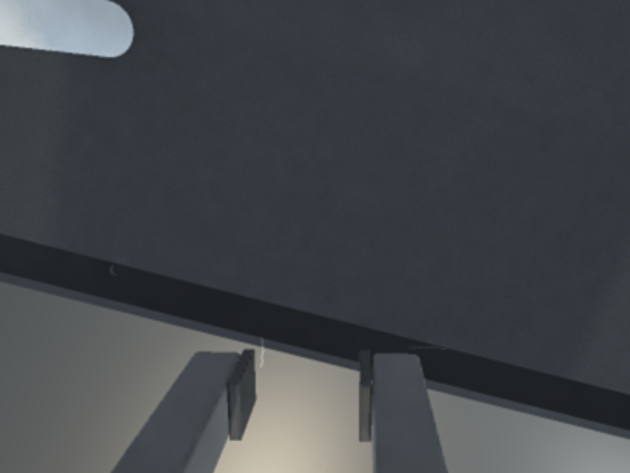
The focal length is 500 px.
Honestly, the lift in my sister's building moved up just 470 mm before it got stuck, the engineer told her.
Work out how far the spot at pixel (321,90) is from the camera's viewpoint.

887 mm

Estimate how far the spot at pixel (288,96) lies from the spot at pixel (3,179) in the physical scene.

561 mm

